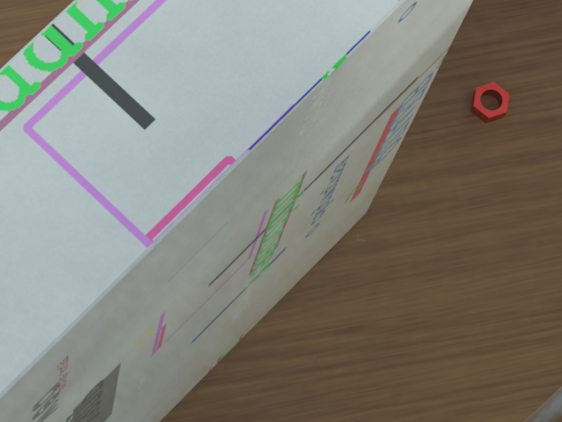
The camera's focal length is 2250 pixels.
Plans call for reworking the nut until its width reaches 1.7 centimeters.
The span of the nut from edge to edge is 1.3 centimeters.
